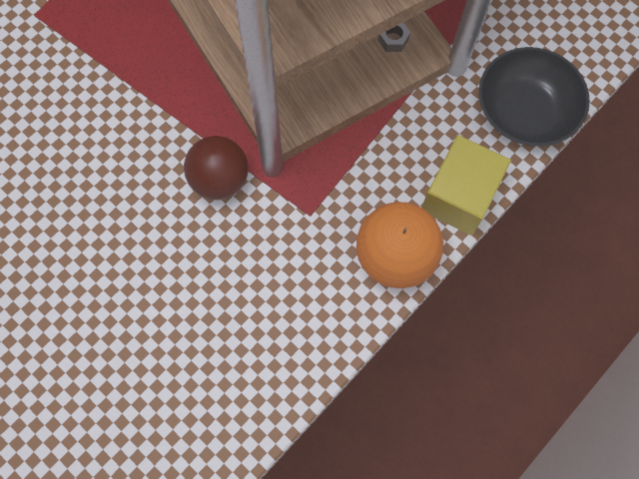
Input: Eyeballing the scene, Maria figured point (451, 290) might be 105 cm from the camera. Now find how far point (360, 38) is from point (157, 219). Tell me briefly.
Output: Roughly 25 cm.
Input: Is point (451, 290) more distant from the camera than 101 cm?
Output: yes
